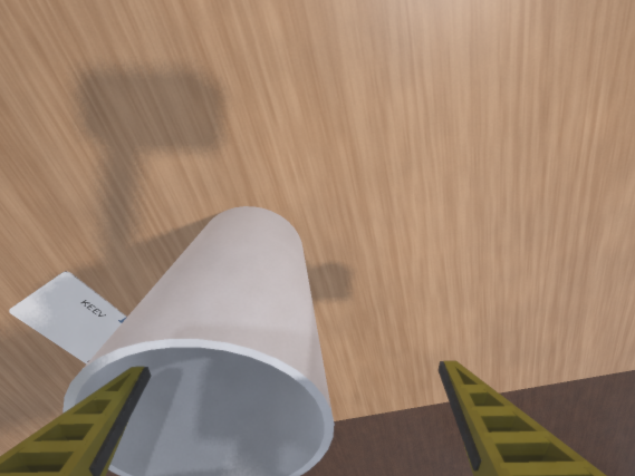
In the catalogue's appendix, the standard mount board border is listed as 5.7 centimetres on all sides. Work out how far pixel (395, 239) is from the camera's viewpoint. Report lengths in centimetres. 19.8 centimetres
